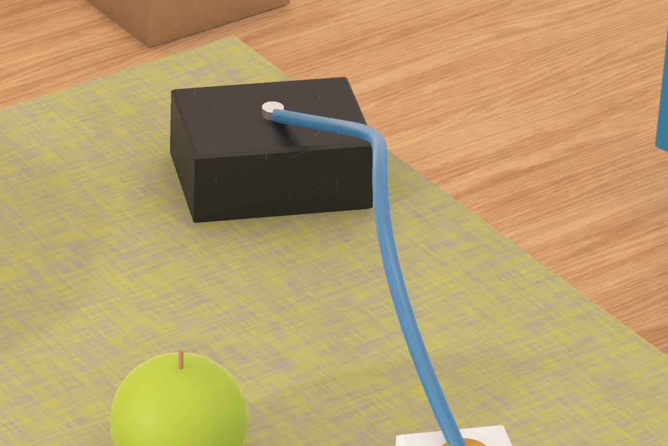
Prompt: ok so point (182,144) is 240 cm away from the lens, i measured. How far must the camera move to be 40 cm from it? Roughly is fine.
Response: 200 cm

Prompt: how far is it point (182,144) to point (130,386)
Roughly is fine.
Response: 34 cm

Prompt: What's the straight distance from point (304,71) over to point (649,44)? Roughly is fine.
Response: 46 cm

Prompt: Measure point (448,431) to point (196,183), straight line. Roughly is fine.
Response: 49 cm

